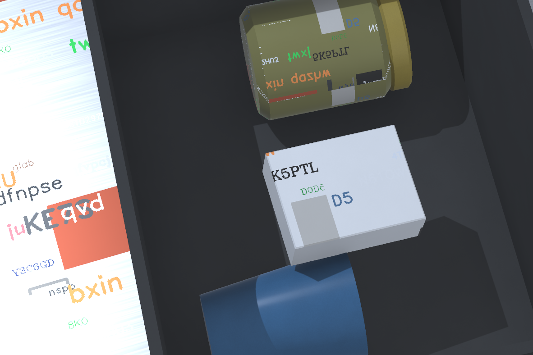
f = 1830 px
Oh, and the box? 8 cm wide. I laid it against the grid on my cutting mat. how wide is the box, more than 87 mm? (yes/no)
no
